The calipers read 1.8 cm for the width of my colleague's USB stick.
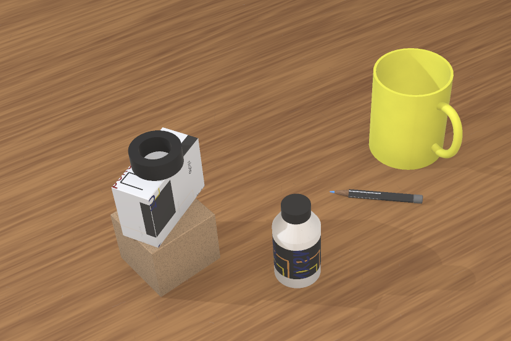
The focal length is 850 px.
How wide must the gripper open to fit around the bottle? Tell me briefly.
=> My estimate is 4.8 cm.
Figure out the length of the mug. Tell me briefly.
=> My estimate is 14.1 cm.
